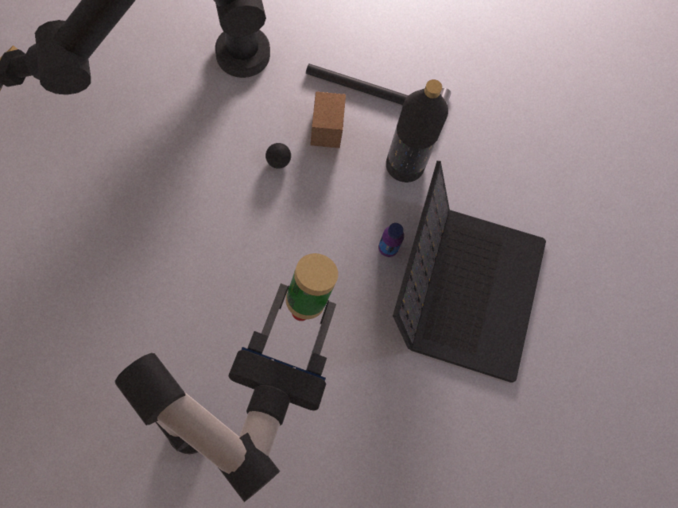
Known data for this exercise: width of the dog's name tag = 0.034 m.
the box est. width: 0.065 m
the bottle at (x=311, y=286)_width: 0.061 m
